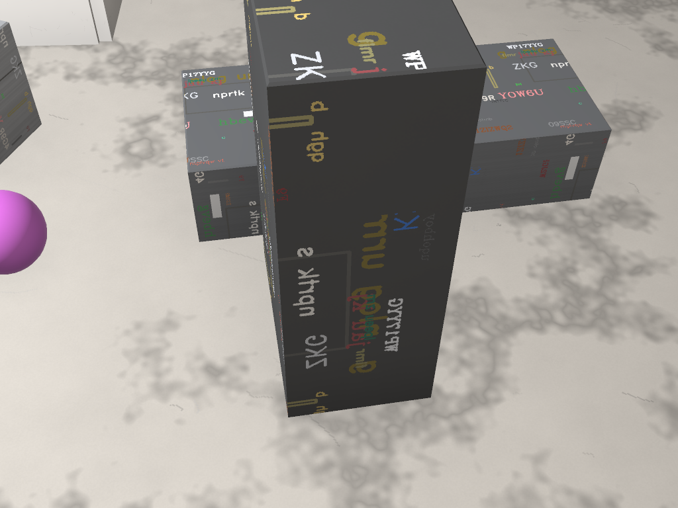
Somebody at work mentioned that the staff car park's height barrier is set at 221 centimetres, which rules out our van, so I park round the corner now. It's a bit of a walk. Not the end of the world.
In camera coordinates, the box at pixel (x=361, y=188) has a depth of 25 centimetres.
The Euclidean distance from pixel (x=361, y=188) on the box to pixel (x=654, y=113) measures 30 centimetres.
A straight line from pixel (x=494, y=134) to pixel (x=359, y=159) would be 17 centimetres long.
